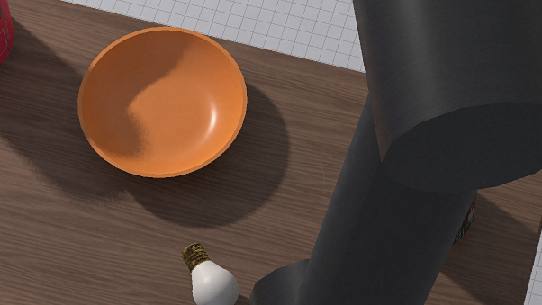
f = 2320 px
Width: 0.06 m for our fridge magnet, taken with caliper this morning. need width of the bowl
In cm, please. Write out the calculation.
Depth: about 171.1 cm
Edges: (77, 102), (246, 102)
Size in pixels = 246 - 77 = 169 px
Actual size = depth * size in pixels / focal length = 171.1 * 169 / 2320 = 12.5 cm
